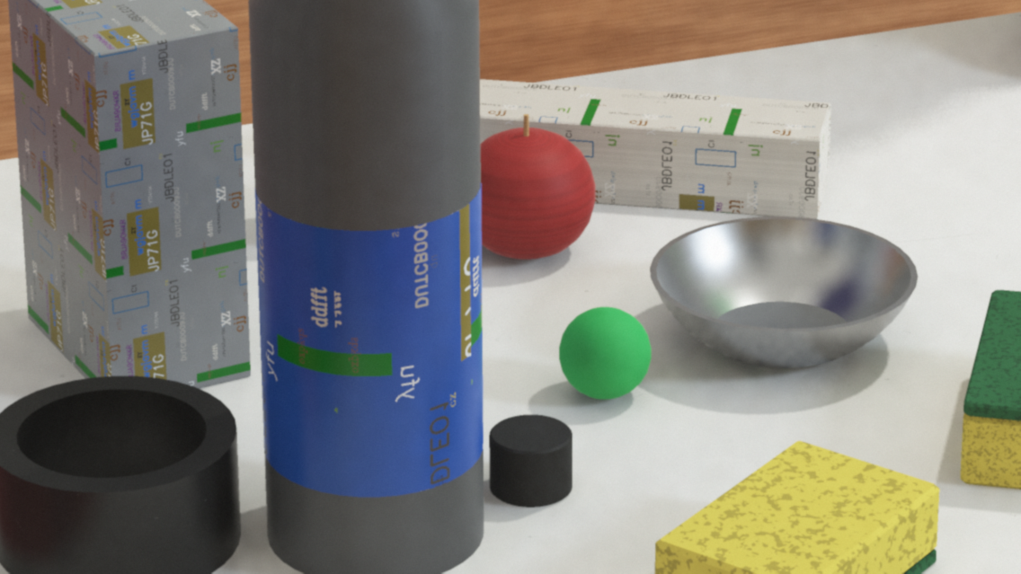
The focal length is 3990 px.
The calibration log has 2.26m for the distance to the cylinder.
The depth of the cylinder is 2.26m.
